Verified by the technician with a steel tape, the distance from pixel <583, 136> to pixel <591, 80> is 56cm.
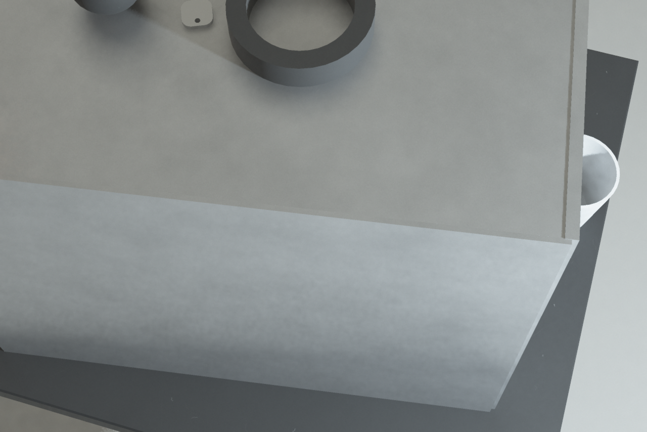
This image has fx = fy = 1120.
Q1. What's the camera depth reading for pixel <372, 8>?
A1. About 79.4cm.

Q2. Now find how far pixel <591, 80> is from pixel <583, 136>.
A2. 56cm.

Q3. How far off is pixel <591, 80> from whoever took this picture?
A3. About 131.1cm.

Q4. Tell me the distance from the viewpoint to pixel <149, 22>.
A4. About 82.2cm.

